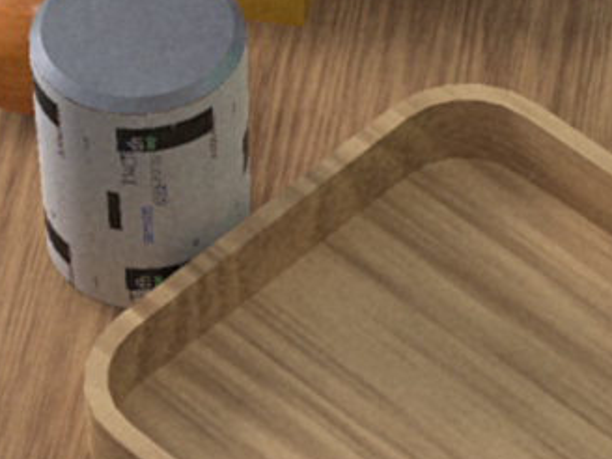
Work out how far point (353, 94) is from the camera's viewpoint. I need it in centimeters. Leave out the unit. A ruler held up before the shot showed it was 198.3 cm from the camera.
198.3
